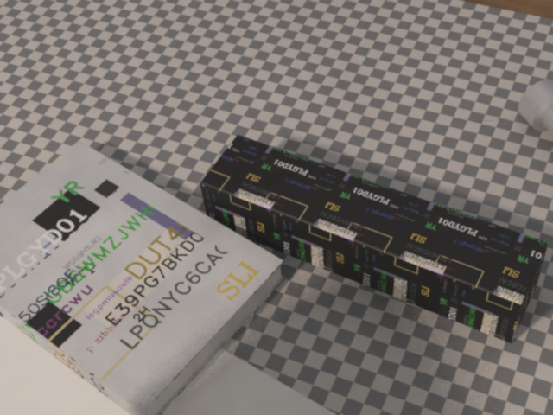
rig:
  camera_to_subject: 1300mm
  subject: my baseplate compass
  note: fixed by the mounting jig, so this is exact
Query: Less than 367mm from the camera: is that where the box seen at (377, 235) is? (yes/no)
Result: no
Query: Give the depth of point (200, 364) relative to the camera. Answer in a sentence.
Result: Point (200, 364) sits about 490mm away.
